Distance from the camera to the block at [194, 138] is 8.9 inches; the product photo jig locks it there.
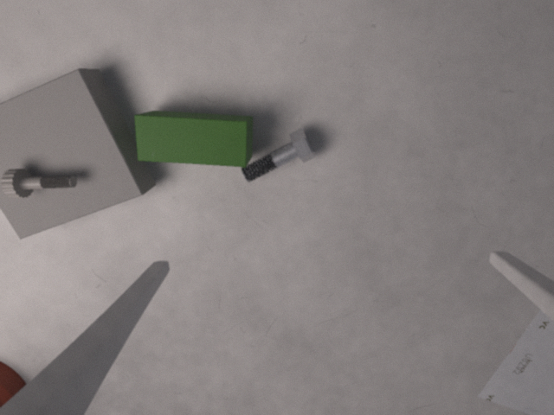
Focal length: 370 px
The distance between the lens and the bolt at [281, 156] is 9.6 inches.
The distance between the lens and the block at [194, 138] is 8.9 inches.
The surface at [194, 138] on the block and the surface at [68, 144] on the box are 3.3 inches apart.
